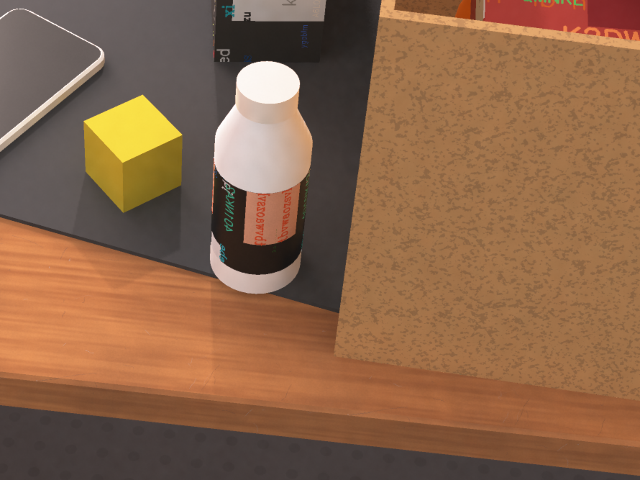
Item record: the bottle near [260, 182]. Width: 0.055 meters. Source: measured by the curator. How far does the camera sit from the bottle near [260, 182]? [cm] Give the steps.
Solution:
Physical size ≈ 5.5 cm (from the question)
Edge pixels: (213, 174), (309, 180)
Size in the image = sqrt((309 - 213)^2 + (180 - 174)^2) = 96 px
Focal length ≈ 1620 px
Distance from the camera = focal length * physical size / size in the image = 1620 * 5.5 / 96 = 92.8 cm
